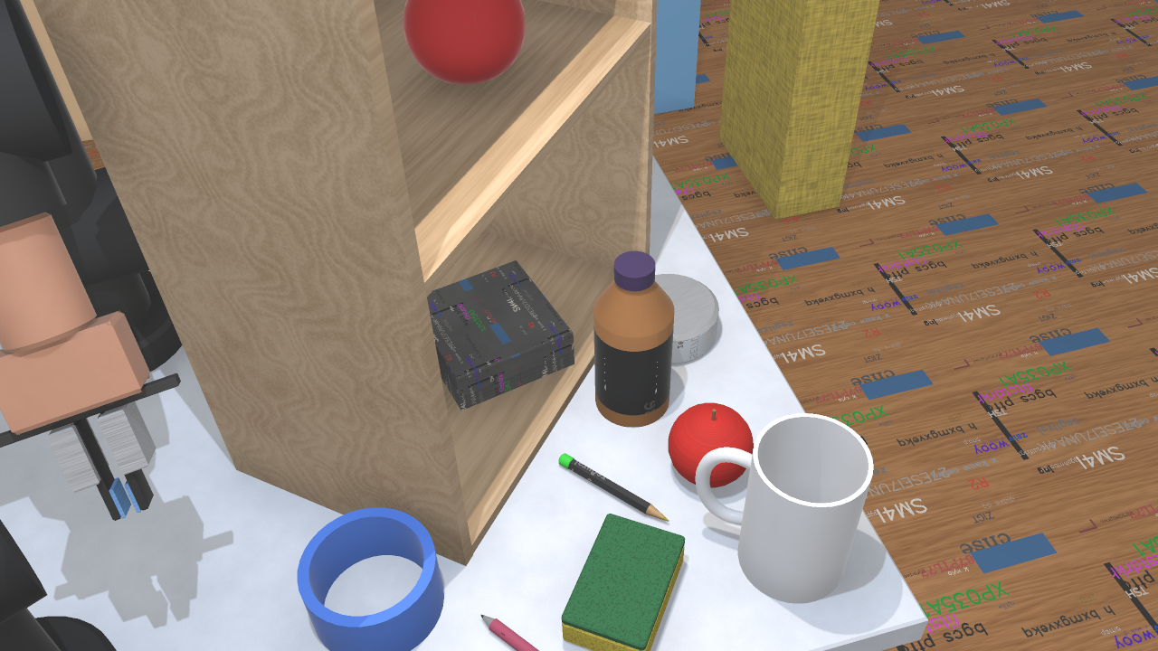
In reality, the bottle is 58 mm wide.
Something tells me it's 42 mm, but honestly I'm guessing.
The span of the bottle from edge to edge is 58 mm.
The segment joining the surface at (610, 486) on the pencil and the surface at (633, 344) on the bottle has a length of 110 mm.
